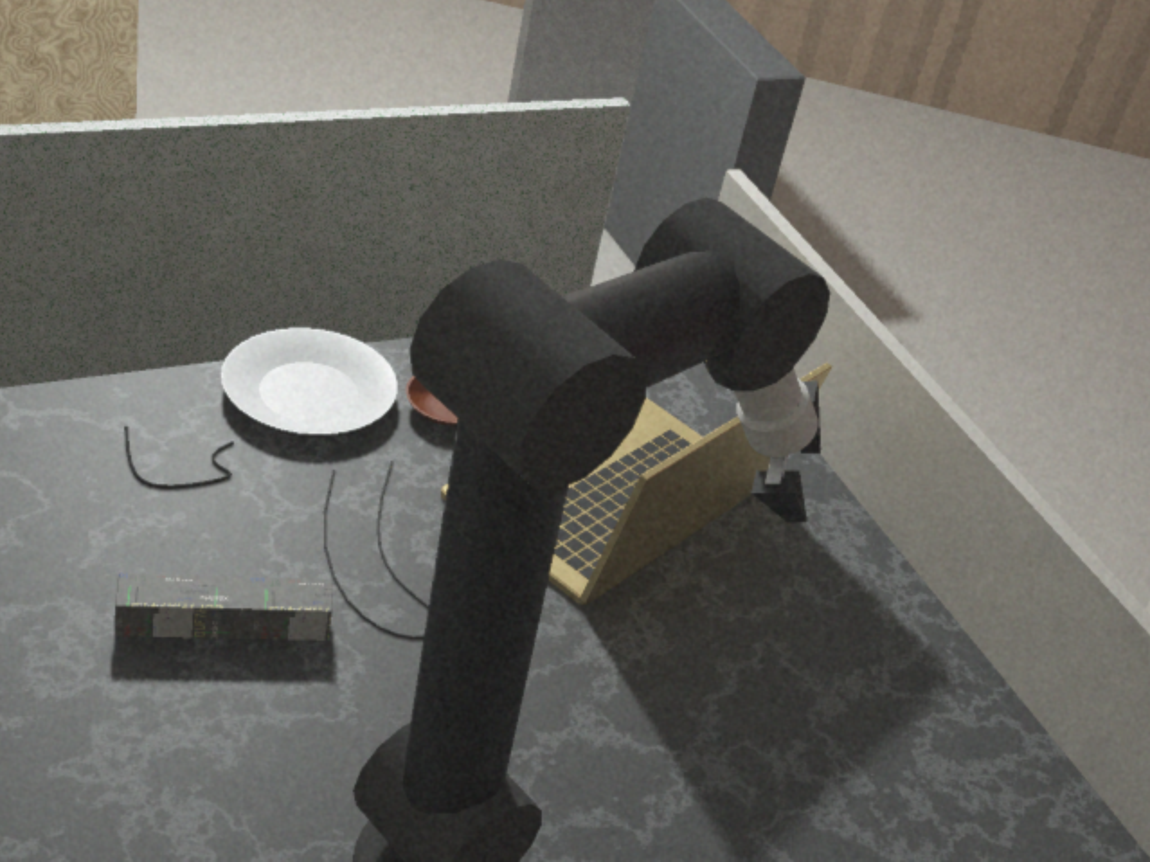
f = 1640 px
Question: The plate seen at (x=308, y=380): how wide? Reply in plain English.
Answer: About 0.18 m across.

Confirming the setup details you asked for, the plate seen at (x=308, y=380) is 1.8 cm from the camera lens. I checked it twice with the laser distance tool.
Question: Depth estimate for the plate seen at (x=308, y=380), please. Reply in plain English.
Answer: About 1.83 m, going by the photo. Is 1.8 cm a typo?

